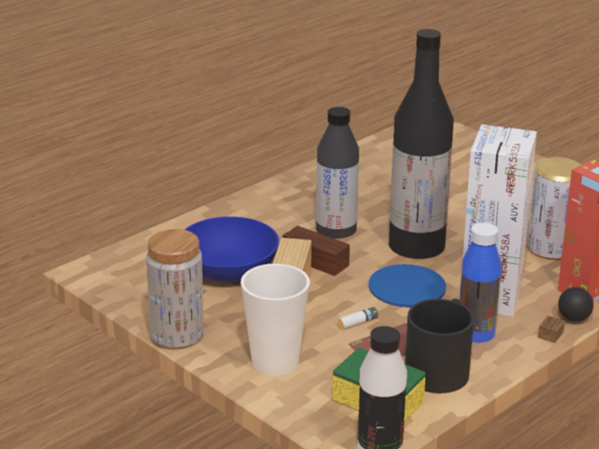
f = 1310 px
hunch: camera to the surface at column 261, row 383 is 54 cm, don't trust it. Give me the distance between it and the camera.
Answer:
Depth: 148 cm.
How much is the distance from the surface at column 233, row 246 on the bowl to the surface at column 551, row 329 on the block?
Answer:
Close to 43 cm.
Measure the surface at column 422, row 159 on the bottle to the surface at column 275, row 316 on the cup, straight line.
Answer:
About 33 cm, straight-line.
